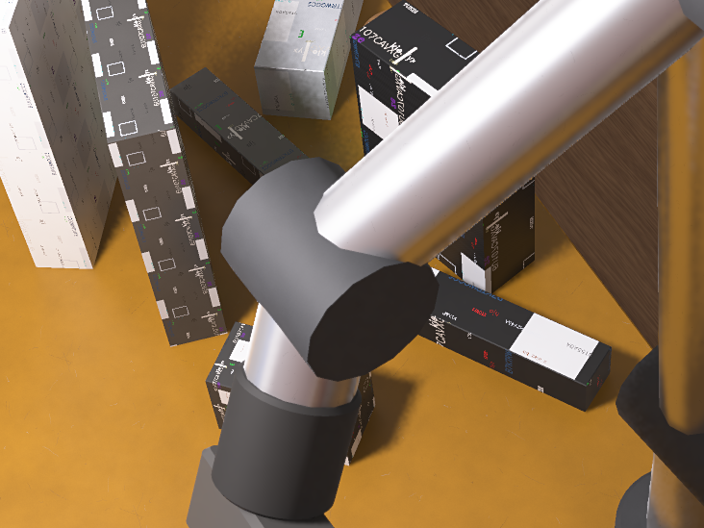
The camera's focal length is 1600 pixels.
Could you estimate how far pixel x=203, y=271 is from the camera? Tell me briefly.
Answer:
Roughly 1.35 metres from the viewpoint.
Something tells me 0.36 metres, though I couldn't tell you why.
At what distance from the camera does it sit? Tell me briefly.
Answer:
It's 1.35 metres away.
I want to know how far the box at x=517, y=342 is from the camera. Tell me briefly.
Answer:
1.34 metres or so.
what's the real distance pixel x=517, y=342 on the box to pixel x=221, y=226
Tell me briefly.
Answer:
I'd say 0.32 metres.
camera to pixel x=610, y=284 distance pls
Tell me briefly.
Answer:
Maybe 2.37 metres.
